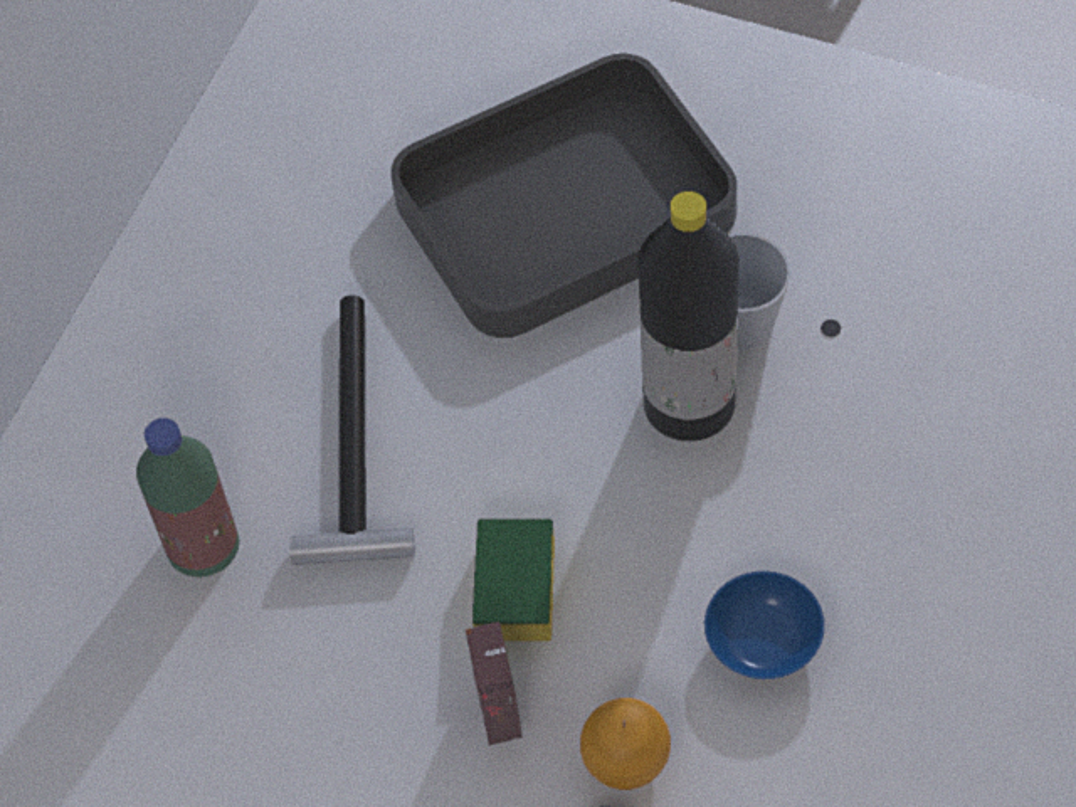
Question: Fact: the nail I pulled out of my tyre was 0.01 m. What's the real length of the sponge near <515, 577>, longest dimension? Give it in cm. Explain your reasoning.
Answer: Depth ≈ 213.6 cm
Opposite edges: (513, 518), (513, 641)
Size in the image = 641 - 518 = 123 px
Focal length ≈ 2390 px
Physical size = depth · size in the image / focal length = 213.6 · 123 / 2390 = 11.0 cm
